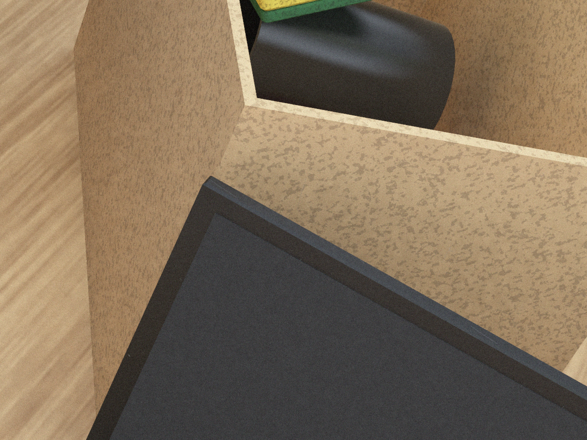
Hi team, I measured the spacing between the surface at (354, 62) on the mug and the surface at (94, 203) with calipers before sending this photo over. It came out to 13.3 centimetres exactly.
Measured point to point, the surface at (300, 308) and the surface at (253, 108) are 6.8 centimetres apart.
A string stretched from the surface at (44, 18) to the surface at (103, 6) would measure 7.6 centimetres.
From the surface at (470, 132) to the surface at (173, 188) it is 20.6 centimetres.
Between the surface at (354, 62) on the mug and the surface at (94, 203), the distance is 13.3 centimetres.
